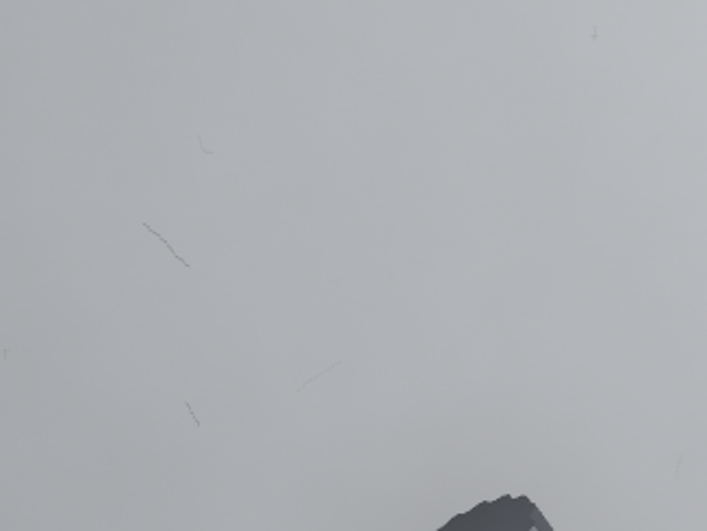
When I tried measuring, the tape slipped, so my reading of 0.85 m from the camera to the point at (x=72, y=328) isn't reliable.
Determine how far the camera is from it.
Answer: 0.221 m
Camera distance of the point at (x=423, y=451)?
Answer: 0.216 m
